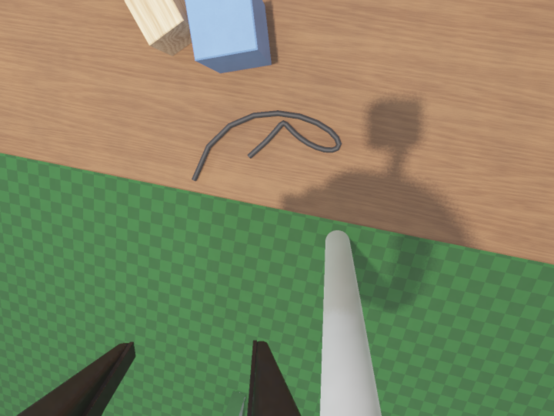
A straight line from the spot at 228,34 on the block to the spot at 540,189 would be 33.3 cm long.
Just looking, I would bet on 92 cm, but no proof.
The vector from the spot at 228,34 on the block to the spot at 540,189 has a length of 33.3 cm.
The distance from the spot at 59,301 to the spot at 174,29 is 163.9 cm.
